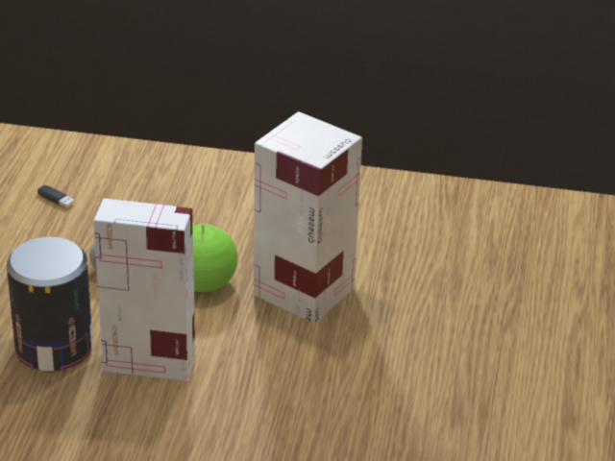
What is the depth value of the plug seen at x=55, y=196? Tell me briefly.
The depth is 6 ft.
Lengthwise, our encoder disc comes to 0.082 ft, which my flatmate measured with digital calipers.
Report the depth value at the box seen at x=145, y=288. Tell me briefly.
Depth: 5 ft.
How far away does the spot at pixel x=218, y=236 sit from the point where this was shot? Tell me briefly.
I'd estimate 5.5 ft.
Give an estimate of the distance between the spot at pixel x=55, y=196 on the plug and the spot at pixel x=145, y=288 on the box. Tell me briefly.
Roughly 1.1 ft in a straight line.
